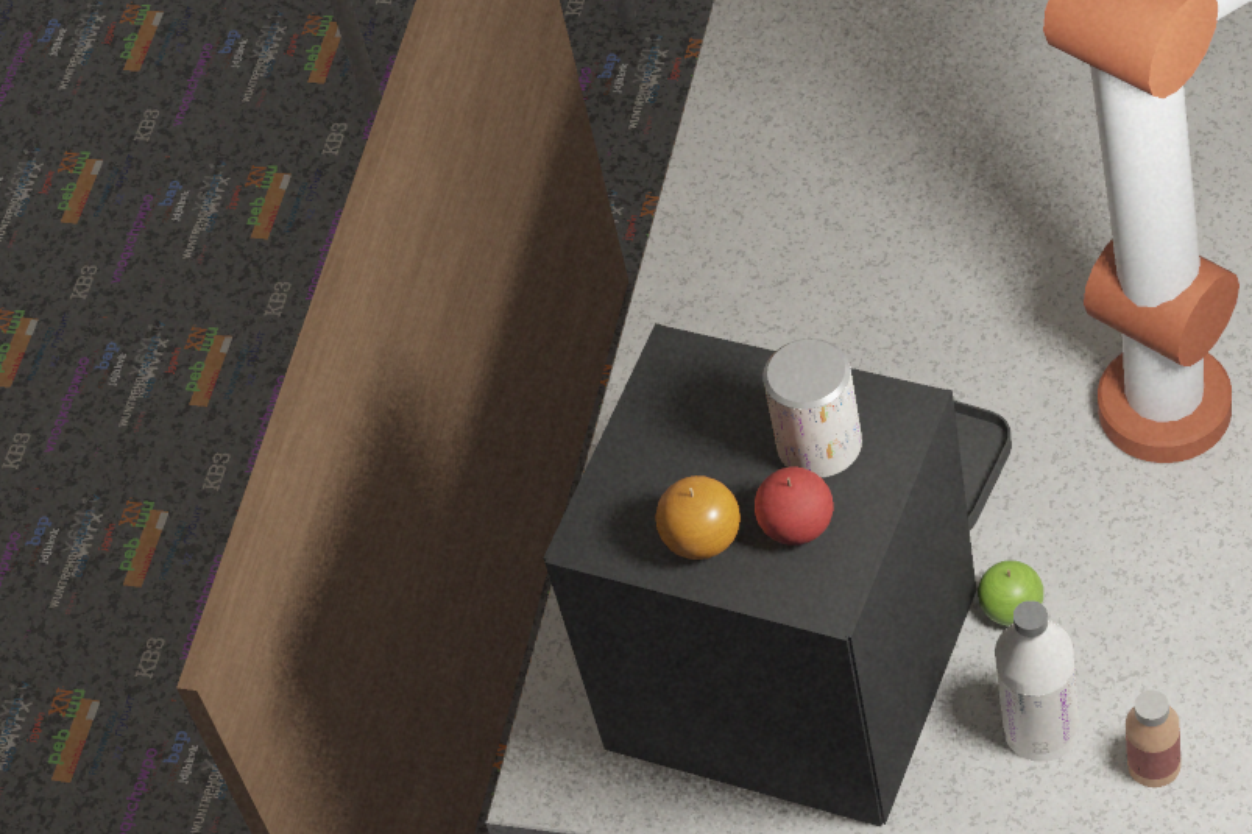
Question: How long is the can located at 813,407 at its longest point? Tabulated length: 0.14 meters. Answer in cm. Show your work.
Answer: Real span = 14.0 cm (given)
Answer: 14.0 cm
